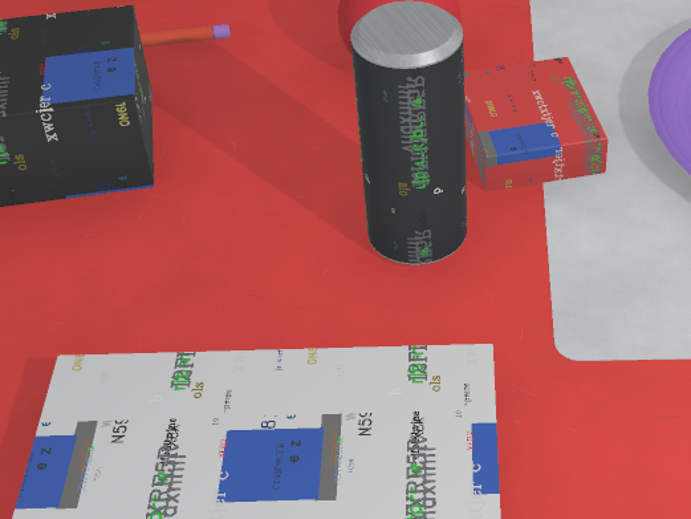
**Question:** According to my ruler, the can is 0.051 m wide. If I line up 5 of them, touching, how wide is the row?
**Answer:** 0.255 m.

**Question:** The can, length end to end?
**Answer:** Approximately 0.137 m.

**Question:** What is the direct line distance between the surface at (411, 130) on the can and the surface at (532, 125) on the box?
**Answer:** Approximately 0.126 m.

